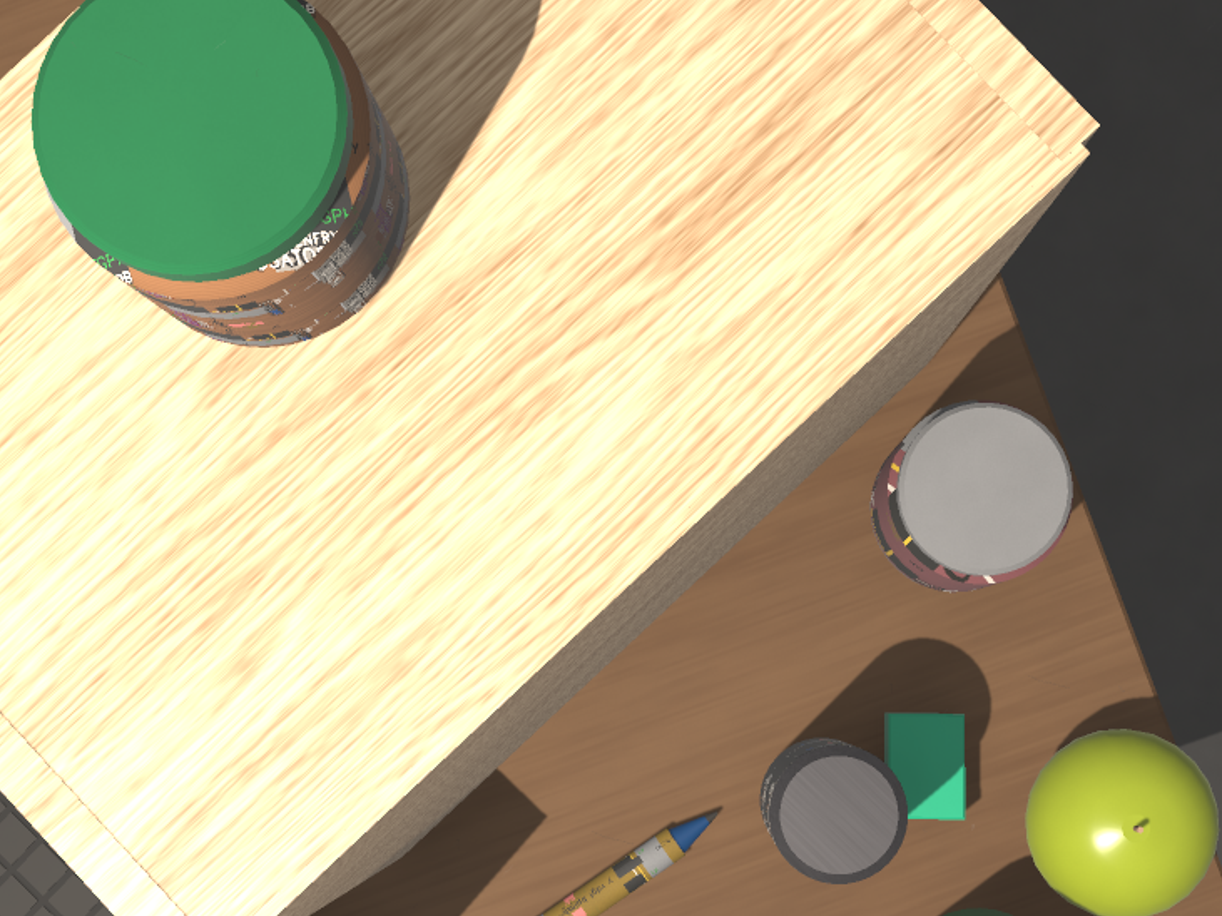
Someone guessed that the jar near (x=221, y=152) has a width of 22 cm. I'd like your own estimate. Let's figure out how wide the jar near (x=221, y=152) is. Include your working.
Depth ≈ 60.1 cm
Edge pixels: (131, 285), (320, 16)
Size in the image = √((320 - 131)² + (285 - 16)²) = 329 px
Focal length ≈ 2720 px
True size = depth · size in the image / focal length = 60.1 · 329 / 2720 = 7.3 cm
